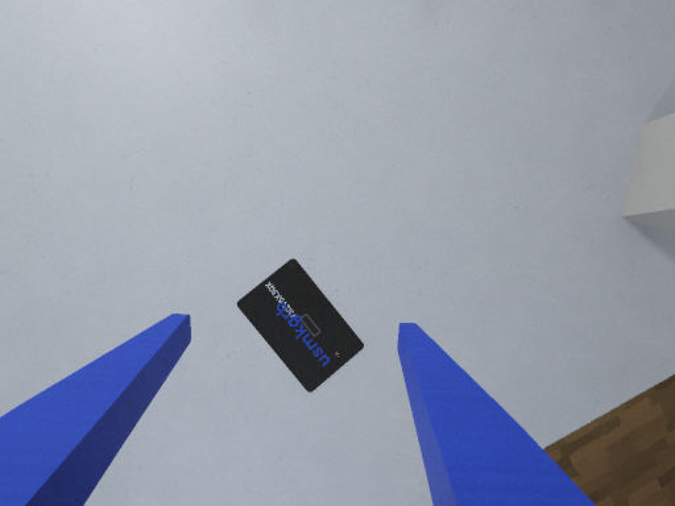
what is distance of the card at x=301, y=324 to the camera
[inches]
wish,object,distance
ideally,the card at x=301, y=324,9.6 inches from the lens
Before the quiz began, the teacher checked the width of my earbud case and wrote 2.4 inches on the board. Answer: about 12.6 inches
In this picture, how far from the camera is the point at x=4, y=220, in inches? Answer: about 11.6 inches
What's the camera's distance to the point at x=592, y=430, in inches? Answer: about 43.2 inches
